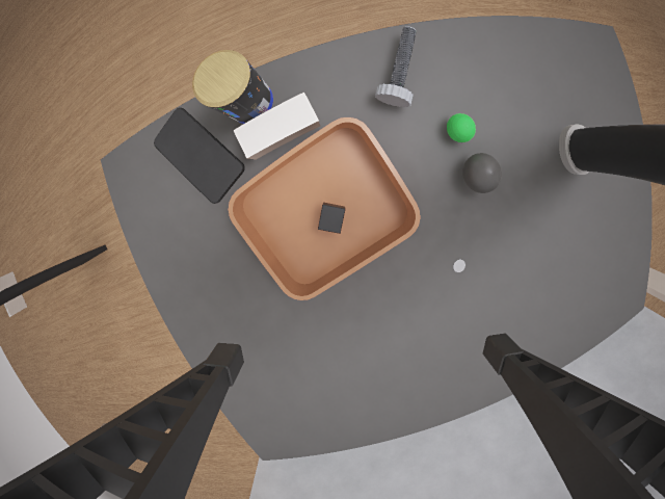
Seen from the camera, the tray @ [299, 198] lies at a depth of 38.8 centimeters.
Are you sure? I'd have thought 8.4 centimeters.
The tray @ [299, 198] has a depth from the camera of 38.8 centimeters.
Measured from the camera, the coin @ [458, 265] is 41.2 centimeters away.
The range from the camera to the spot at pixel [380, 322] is 44 centimeters.
